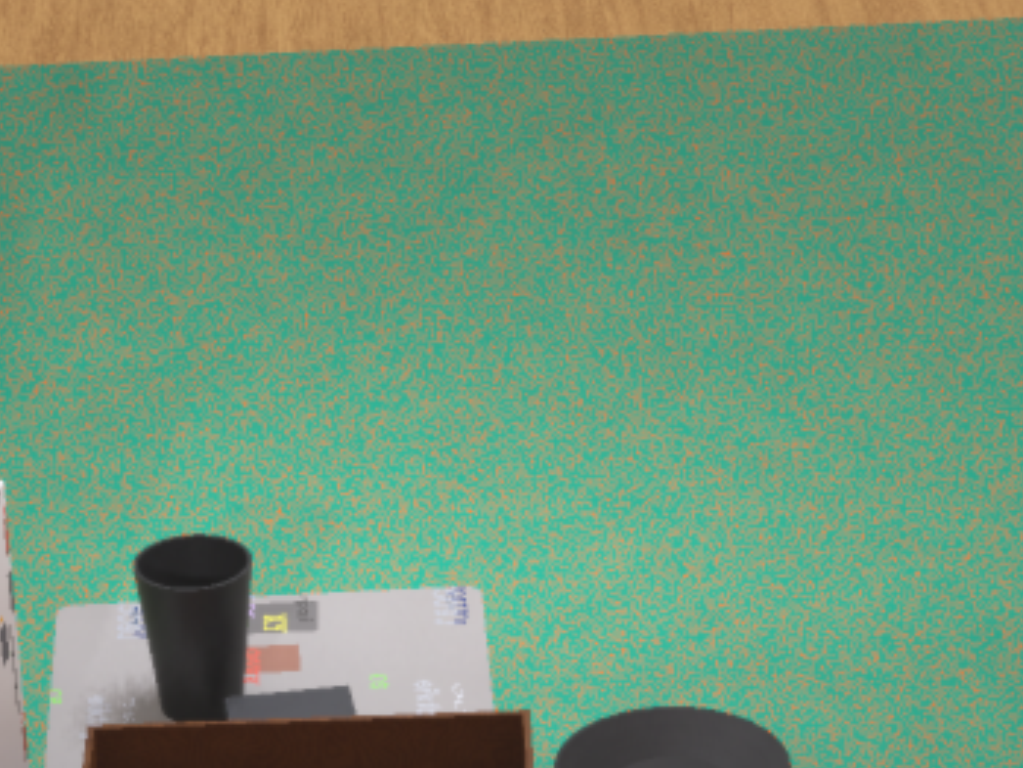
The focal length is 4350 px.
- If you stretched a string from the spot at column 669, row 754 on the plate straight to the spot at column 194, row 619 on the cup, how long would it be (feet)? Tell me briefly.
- Estimated: 1 ft.
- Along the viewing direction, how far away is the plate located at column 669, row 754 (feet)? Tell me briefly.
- The depth is 8.8 ft.
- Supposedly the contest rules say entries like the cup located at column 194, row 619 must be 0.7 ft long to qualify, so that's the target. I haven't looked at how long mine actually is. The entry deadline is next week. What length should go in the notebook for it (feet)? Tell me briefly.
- That's around 0.4 ft.
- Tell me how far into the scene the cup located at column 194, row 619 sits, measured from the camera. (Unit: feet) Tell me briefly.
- Around 8.8 ft.
